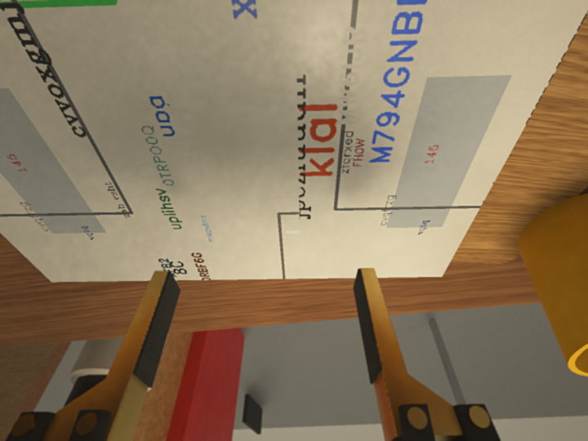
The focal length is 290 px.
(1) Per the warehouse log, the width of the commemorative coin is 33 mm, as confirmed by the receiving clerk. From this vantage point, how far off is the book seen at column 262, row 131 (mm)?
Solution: 116
